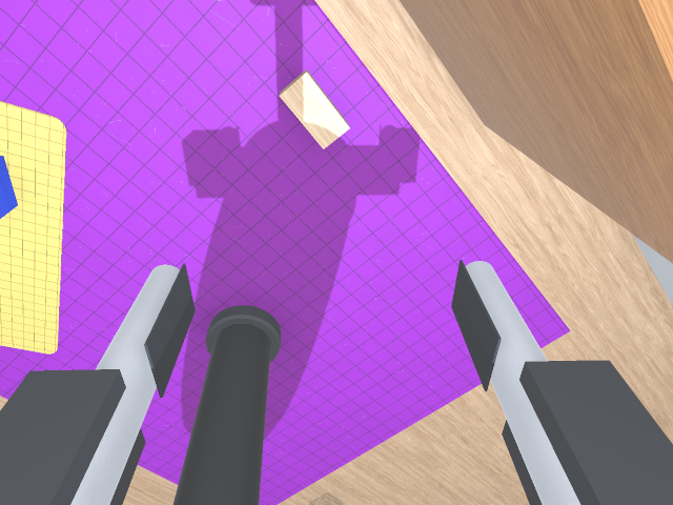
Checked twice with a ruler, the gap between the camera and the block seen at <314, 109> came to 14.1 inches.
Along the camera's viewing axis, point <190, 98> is 14.2 inches out.
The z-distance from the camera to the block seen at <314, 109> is 14.1 inches.
